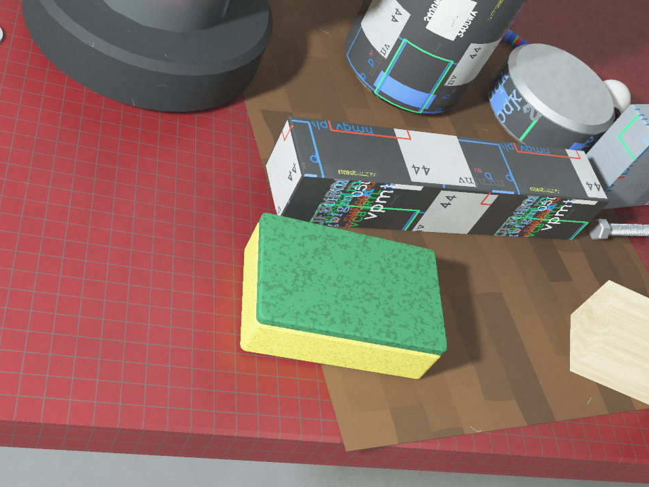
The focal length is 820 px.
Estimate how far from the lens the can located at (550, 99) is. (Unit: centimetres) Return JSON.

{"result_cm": 53.6}

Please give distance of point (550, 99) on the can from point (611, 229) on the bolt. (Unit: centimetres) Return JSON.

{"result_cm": 9.4}

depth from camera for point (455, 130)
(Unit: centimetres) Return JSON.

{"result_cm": 53.7}

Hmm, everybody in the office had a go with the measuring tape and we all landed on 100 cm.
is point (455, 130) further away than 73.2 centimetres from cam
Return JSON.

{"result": true}

